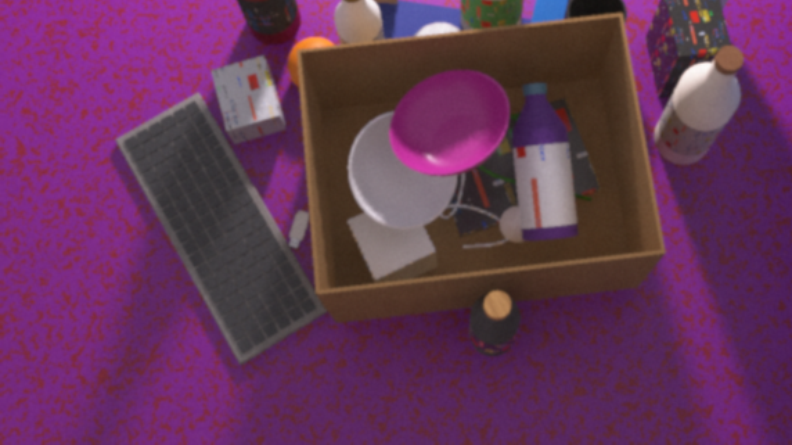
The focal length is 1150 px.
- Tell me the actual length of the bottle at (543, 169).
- 0.19 m.
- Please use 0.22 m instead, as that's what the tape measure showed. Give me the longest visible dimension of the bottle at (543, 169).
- 0.22 m.
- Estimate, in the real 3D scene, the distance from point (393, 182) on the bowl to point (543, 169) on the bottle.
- 0.22 m.
